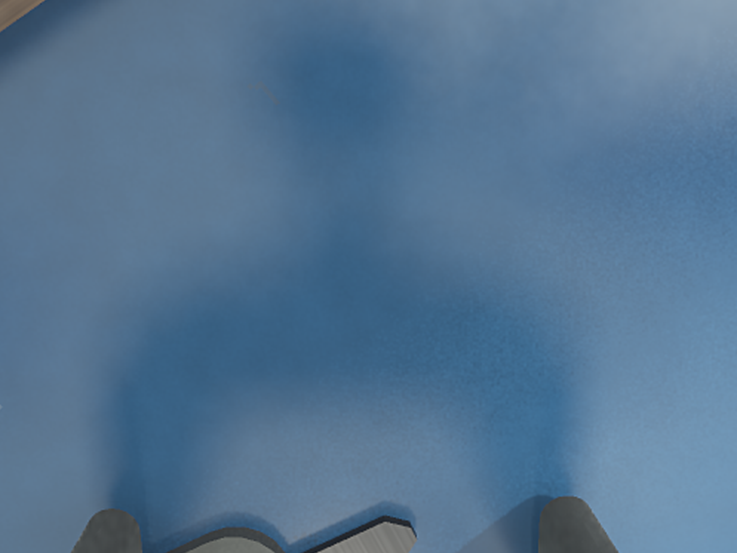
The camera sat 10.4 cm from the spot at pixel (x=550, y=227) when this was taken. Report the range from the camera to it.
10.4 cm
